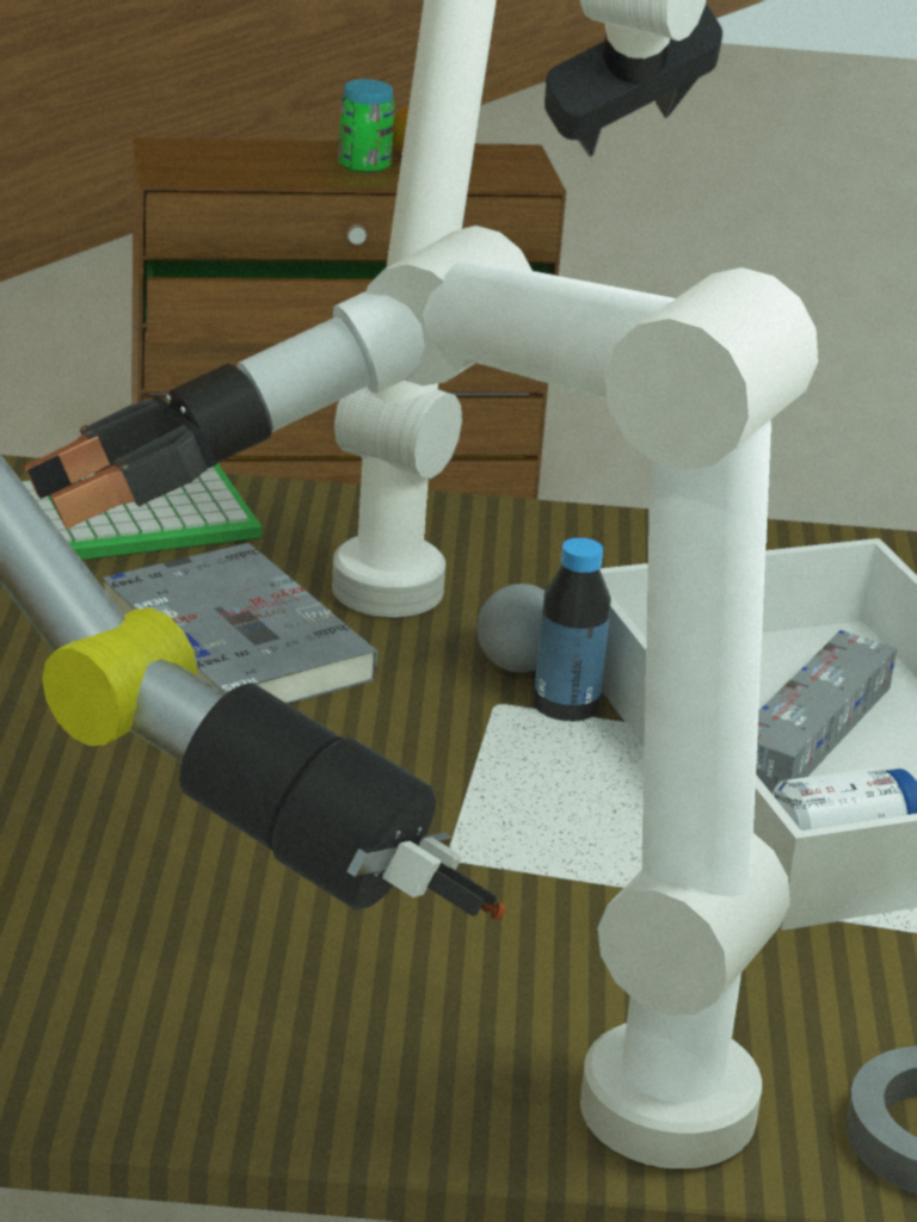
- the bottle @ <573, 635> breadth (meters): 0.05
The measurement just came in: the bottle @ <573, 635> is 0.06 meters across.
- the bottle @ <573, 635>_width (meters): 0.06
